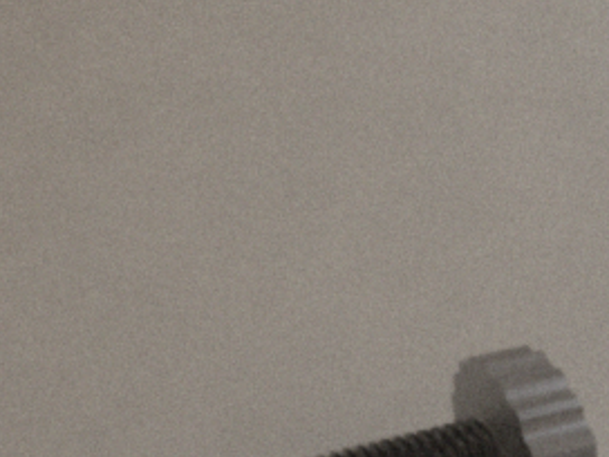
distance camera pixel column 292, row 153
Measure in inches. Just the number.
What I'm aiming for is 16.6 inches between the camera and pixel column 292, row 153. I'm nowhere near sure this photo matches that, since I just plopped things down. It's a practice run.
12.6

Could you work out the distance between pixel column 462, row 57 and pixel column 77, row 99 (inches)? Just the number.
7.6

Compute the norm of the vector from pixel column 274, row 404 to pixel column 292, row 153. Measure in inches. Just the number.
5

